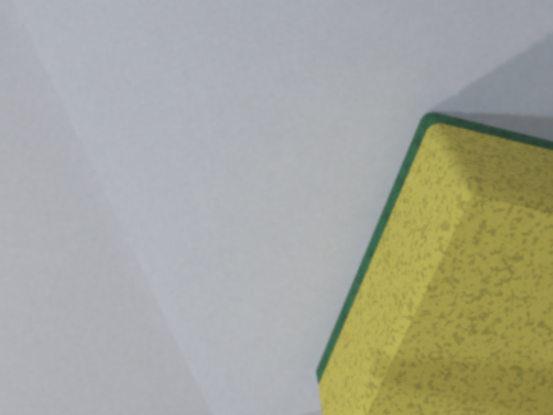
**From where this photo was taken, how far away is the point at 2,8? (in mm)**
182 mm

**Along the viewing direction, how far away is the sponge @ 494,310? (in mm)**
178 mm

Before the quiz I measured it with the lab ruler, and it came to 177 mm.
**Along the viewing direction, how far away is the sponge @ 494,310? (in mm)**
177 mm

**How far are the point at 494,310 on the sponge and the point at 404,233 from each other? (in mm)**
27 mm

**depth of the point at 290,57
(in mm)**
188 mm

